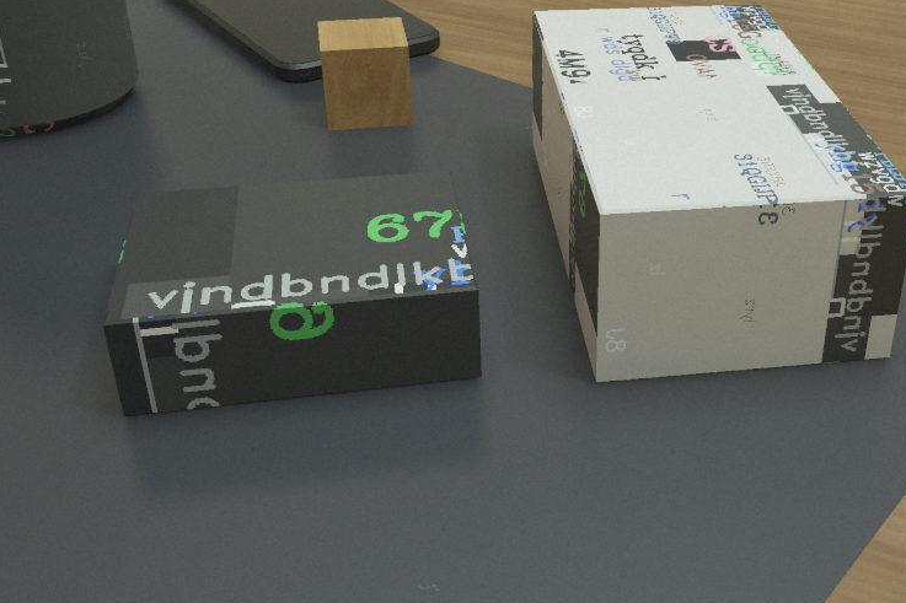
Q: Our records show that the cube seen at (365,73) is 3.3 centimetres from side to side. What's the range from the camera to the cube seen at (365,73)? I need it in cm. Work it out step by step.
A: Actual size = 3.3 cm (as stated)
Edge pixels: (324, 75), (408, 69)
Size in the image = √((408 − 324)² + (75 − 69)²) = 84 px
Focal length ≈ 1180 px
Distance = focal length × actual size / size in the image = 1180 × 3.3 / 84 = 46.4 cm
